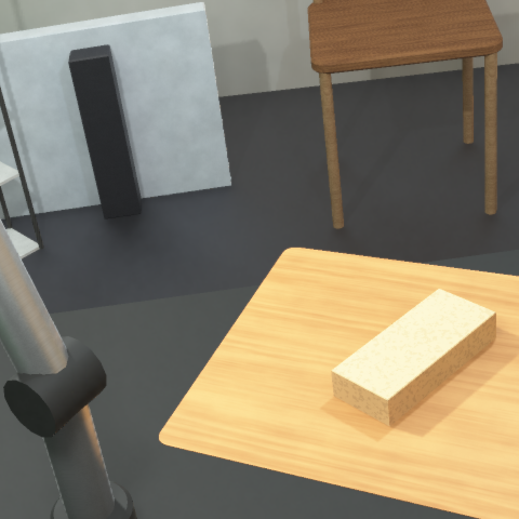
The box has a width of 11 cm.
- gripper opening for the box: 11 cm
